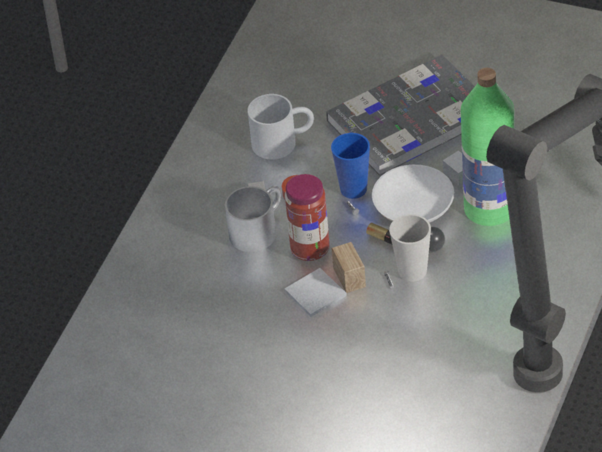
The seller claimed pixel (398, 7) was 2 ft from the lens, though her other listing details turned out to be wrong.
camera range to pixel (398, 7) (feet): 15.6
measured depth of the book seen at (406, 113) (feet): 14.8
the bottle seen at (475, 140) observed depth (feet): 13.8
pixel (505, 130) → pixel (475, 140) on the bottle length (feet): 1.7
